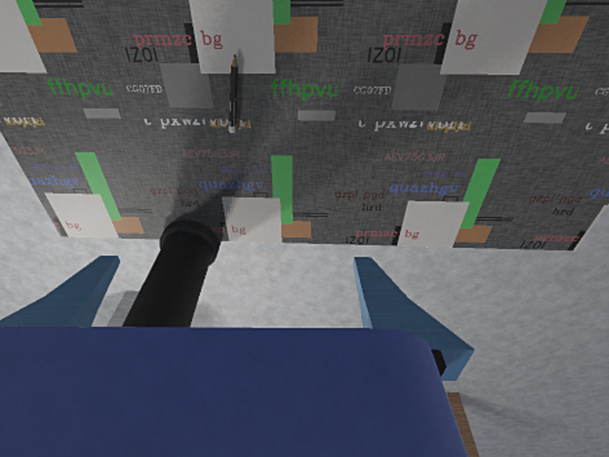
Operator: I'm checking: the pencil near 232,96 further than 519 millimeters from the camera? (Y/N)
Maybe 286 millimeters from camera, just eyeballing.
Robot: N
